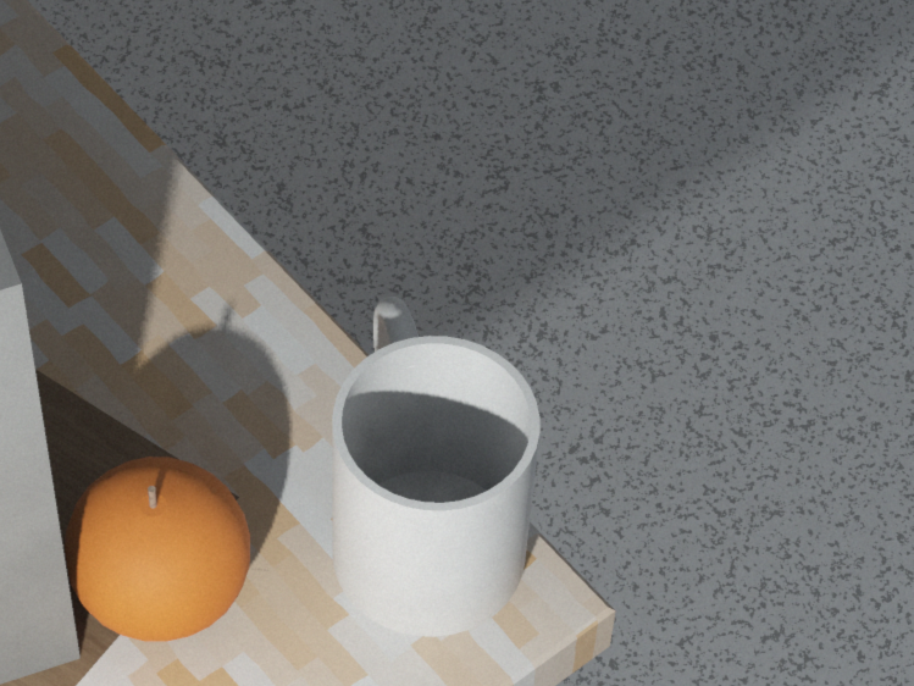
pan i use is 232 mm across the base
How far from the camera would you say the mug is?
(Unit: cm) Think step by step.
True size ≈ 6.6 cm
Edge pixels: (333, 457), (534, 480)
Size in pixels = √((534 − 333)² + (480 − 457)²) = 202 px
Focal length ≈ 2960 px
Depth = focal length × true size ÷ size in pixels = 2960 × 6.6 ÷ 202 = 96.7 cm
